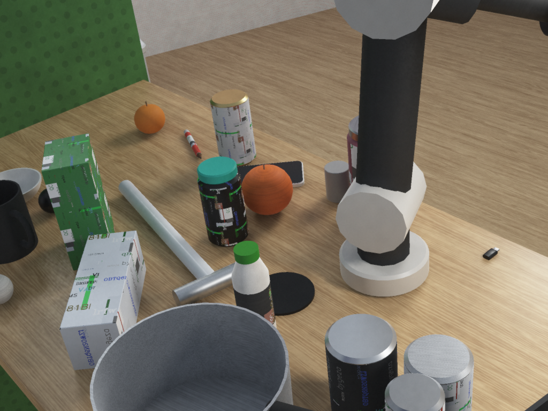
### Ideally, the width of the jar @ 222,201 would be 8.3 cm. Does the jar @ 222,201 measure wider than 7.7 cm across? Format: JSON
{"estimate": false}

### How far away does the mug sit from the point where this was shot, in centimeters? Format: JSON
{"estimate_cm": 111.5}

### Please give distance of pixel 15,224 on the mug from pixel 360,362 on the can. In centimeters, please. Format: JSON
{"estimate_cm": 62}

